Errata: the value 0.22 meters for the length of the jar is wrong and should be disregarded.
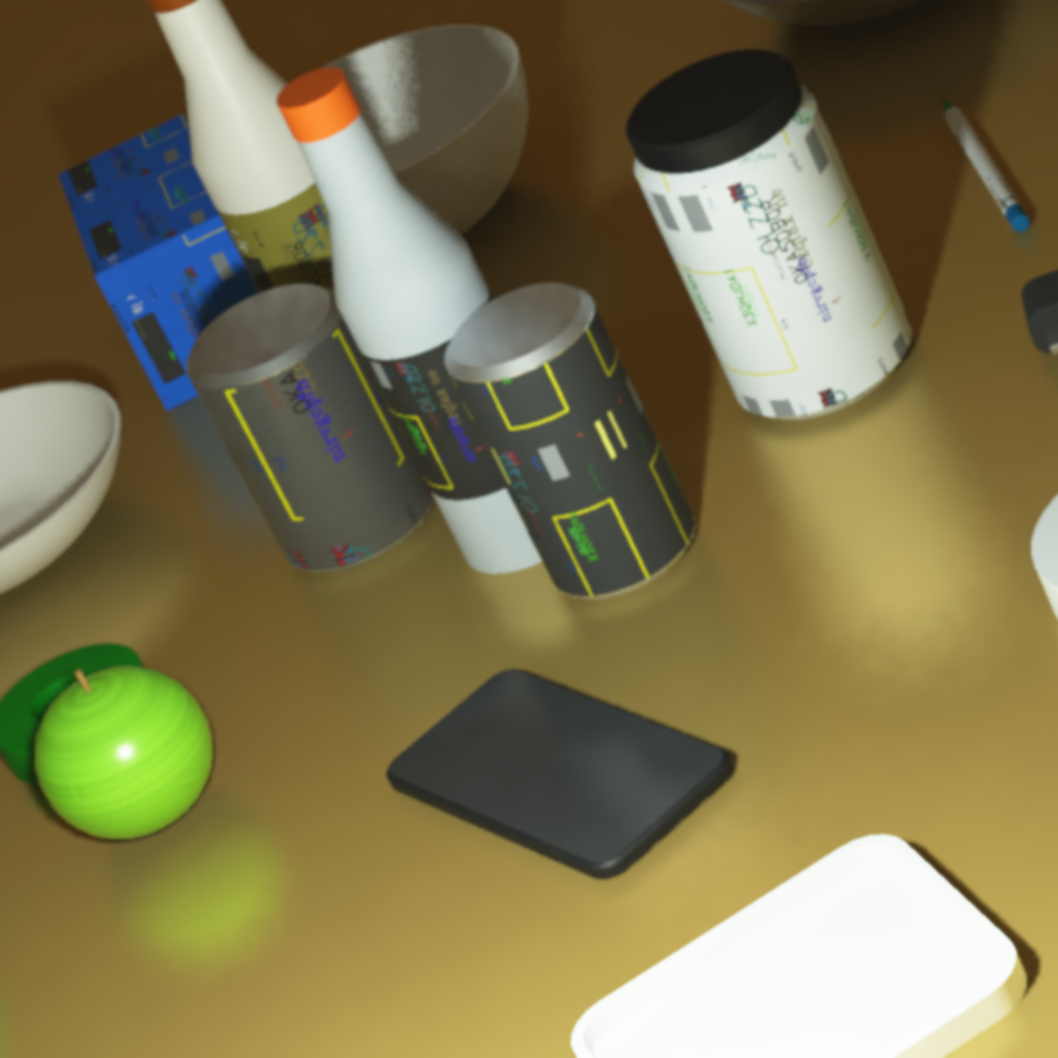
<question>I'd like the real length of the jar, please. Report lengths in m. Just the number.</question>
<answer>0.16</answer>
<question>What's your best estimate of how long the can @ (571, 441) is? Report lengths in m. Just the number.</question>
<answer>0.13</answer>
